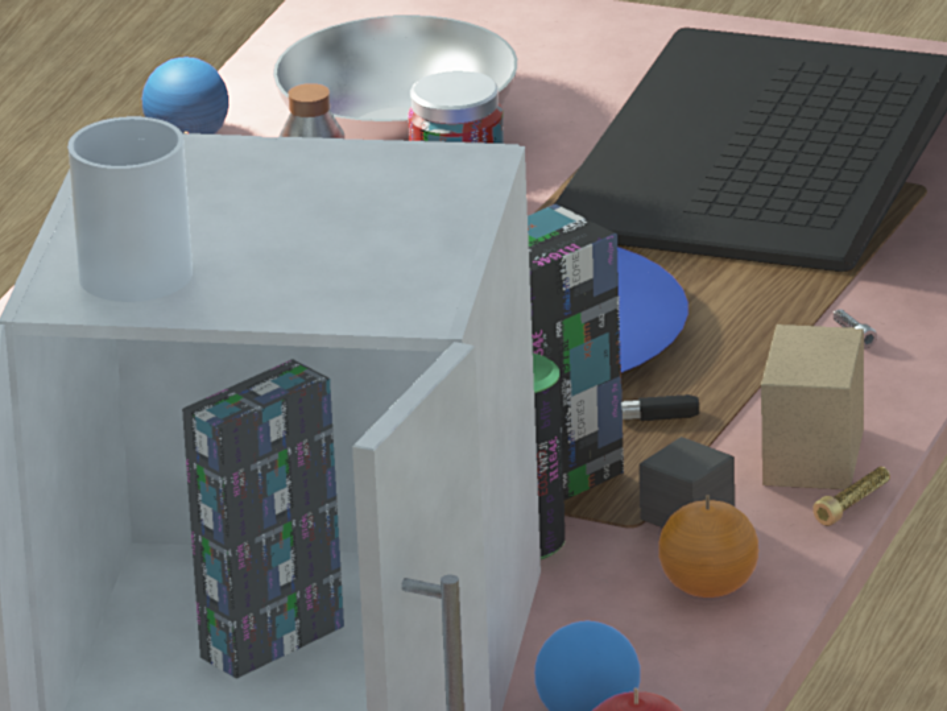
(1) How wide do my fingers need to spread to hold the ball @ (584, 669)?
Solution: 7 cm
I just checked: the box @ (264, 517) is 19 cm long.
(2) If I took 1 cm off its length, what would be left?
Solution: 18 cm
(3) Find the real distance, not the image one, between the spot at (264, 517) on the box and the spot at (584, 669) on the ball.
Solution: 23 cm
